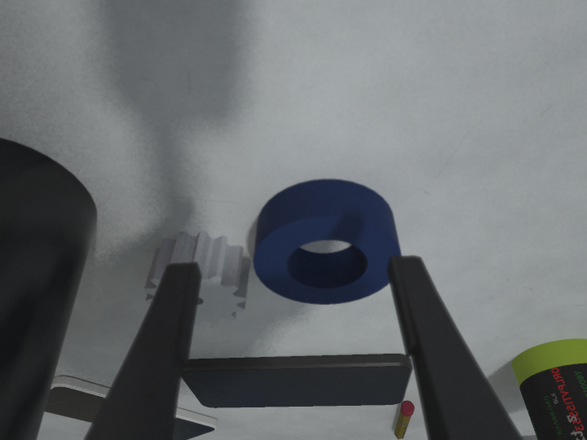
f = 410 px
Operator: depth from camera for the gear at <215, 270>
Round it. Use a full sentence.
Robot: The distance from the camera to the gear at <215, 270> is 17 centimetres.
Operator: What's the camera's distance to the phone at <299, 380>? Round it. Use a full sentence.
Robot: The phone at <299, 380> is at a depth of 28 centimetres.
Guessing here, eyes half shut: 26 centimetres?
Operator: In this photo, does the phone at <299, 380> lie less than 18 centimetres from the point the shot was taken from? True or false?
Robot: false
